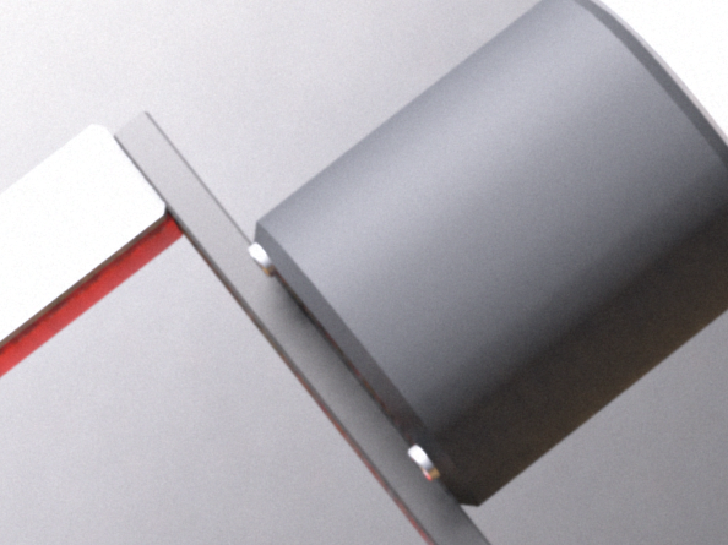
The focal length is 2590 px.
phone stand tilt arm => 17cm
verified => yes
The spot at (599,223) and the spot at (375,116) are 44.9cm apart.
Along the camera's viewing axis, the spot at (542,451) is 34.8cm out.
